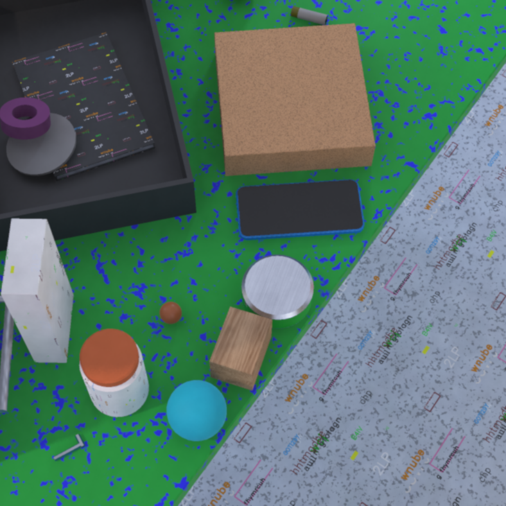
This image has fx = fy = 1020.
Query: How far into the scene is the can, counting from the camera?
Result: 47.1 in
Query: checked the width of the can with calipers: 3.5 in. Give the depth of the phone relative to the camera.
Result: 51 in
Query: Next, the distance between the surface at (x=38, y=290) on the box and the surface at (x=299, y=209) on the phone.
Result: 15.3 in
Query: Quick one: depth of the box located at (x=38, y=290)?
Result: 41.1 in
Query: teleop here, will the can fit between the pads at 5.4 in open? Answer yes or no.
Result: Yes
